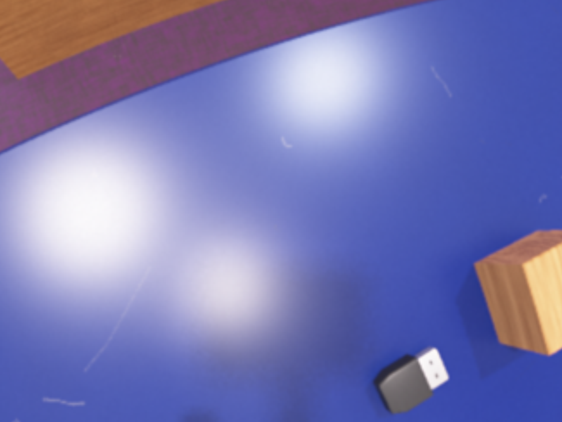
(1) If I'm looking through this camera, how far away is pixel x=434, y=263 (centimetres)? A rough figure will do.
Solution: 24
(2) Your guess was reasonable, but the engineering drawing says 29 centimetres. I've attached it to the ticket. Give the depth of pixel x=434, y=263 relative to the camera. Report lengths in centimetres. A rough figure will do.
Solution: 29
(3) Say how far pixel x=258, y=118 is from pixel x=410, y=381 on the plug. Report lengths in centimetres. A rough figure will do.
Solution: 15
